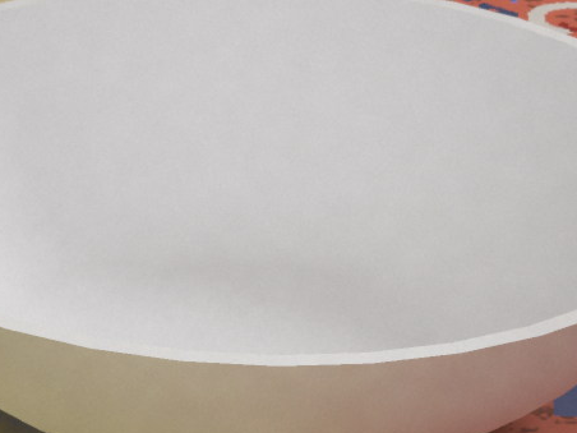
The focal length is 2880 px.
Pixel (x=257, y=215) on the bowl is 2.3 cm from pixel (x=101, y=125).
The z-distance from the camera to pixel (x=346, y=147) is 37.1 cm.
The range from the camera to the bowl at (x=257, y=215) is 36.8 cm.
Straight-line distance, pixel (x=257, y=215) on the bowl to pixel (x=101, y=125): 2.3 cm.
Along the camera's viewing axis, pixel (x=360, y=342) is 34.1 cm out.
